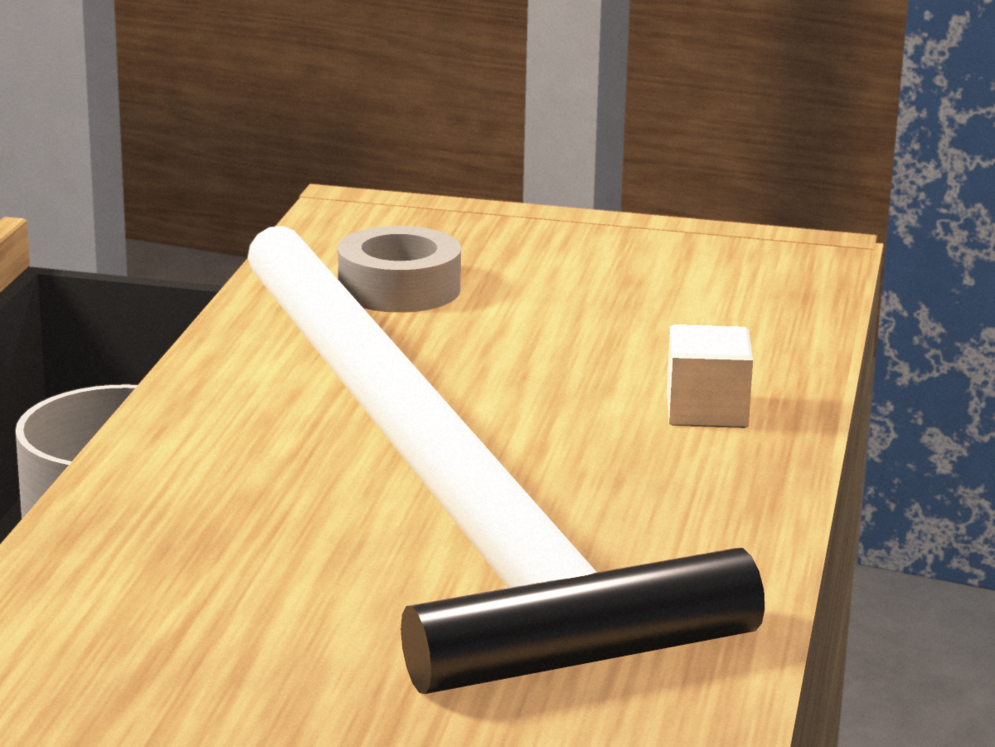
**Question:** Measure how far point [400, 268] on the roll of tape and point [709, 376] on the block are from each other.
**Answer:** 161 mm

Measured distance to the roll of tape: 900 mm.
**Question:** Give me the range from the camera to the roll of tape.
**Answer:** 900 mm

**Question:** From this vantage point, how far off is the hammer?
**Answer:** 705 mm

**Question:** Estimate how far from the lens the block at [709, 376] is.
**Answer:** 808 mm

